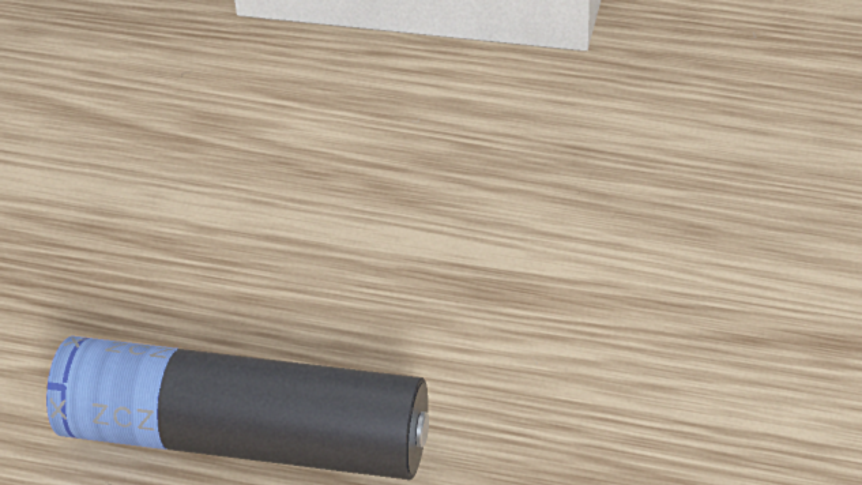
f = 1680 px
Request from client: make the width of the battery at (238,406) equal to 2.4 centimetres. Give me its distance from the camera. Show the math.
Physical size ≈ 1.7 cm
Edges: (231, 456), (244, 357)
Size in pixels = √((244 − 231)² + (456 − 357)²) = 100 px
Depth = focal length × physical size / size in pixels = 1680 × 1.7 / 100 = 28.6 cm
